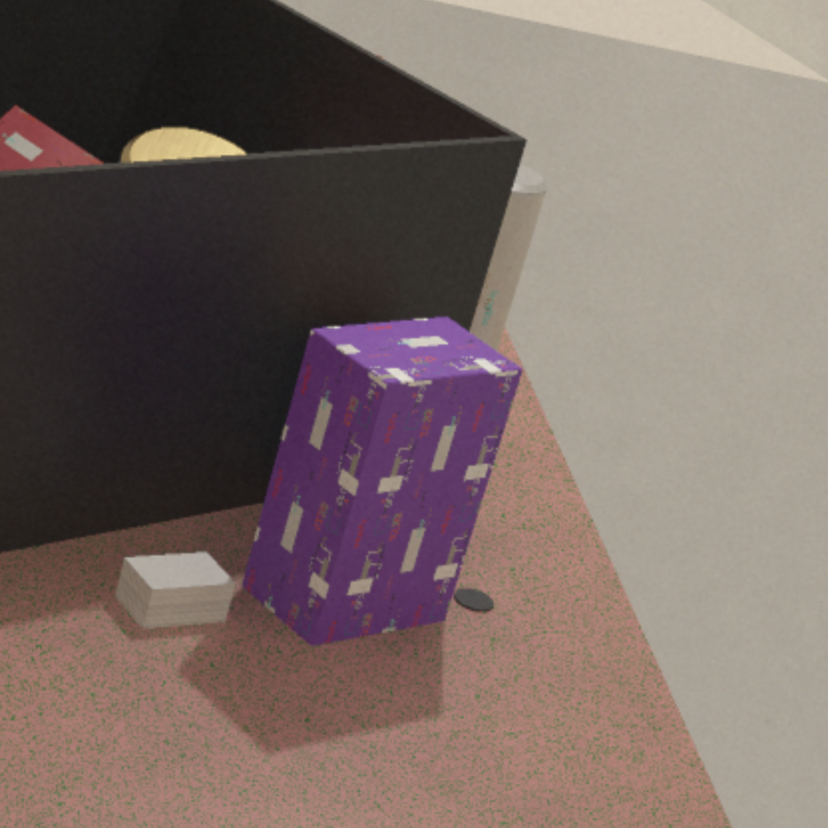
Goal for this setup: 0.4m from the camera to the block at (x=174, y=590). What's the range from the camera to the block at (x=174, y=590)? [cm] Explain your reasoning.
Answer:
True size ≈ 6.1 cm
Opposite edges: (116, 594), (233, 586)
Apparent size = √((233 − 116)² + (594 − 586)²) = 117 px
Focal length ≈ 2620 px
Distance = focal length × true size / apparent size = 2620 × 6.1 / 117 = 136.6 cm
